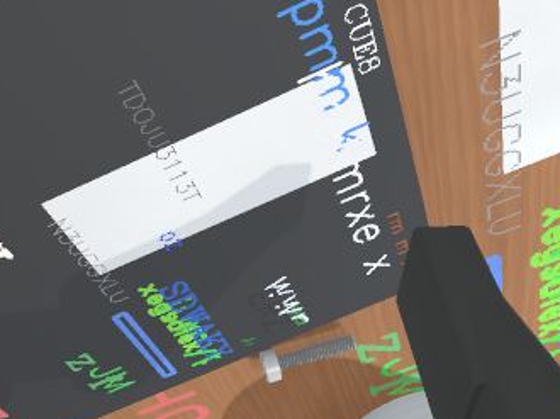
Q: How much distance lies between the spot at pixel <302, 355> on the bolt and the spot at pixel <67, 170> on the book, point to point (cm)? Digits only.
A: 10.8
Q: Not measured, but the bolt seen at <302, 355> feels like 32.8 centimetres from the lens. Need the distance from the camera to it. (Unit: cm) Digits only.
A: 21.9
